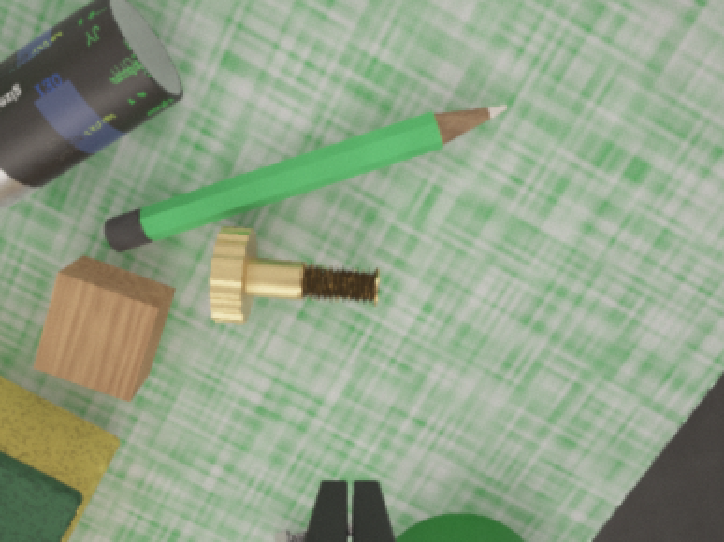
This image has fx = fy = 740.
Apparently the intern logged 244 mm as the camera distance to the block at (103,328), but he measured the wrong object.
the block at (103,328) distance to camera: 218 mm
